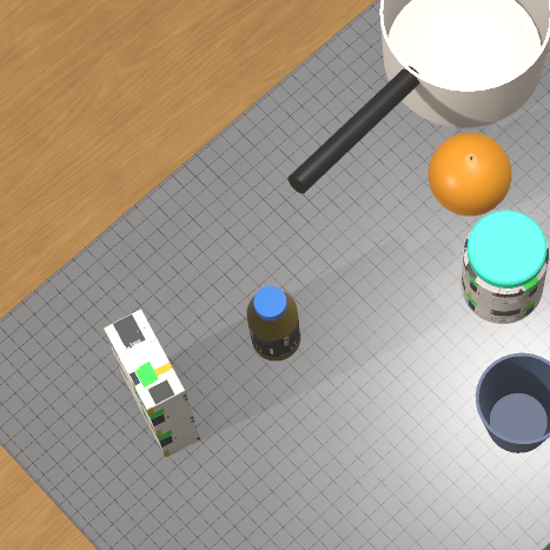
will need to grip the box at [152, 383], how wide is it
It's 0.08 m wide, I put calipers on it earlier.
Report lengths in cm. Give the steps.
True size = 8.0 cm (your figure)
So the width is 8.0 cm.
